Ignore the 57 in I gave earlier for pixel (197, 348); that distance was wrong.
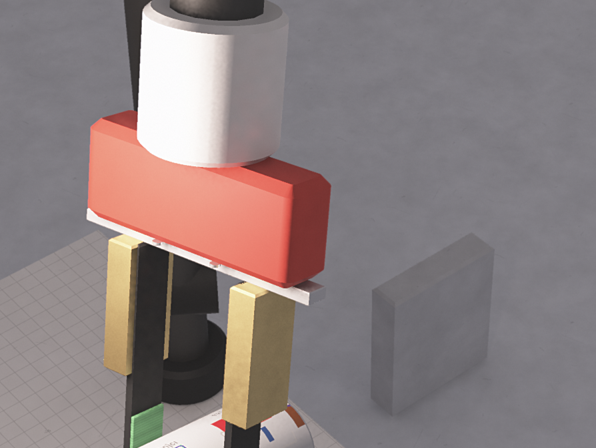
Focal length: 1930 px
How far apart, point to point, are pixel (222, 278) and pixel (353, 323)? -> 8.4 in
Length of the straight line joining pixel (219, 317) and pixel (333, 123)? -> 18.9 in
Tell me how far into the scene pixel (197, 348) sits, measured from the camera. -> 56.6 in
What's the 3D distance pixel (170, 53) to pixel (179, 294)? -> 23.6 in
